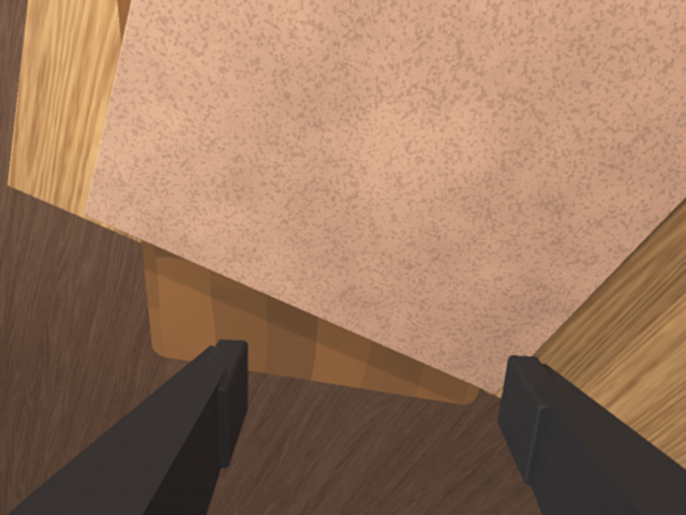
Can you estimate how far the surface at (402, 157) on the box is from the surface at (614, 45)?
9.3 centimetres
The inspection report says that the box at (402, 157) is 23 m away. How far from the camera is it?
Roughly 22.7 centimetres. The 23 m figure must have the wrong number or unit.
